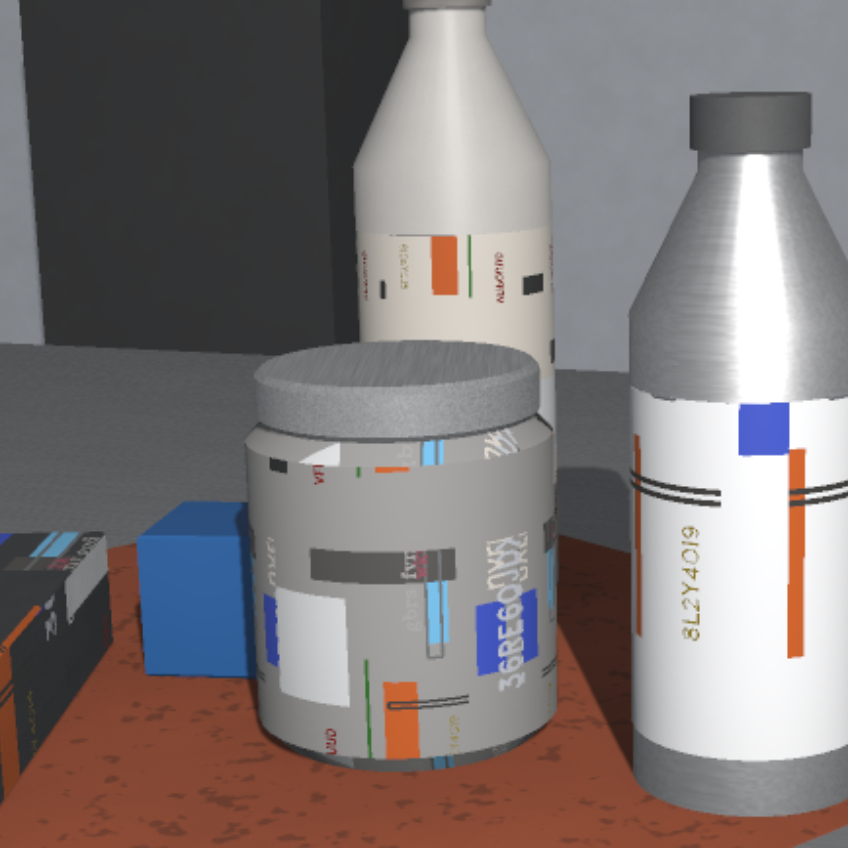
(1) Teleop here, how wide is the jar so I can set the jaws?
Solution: Probably around 0.082 metres.
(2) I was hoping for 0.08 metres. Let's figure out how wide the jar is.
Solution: My estimate is 0.082 metres.
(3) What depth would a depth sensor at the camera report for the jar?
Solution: The jar sits about 0.523 metres away.
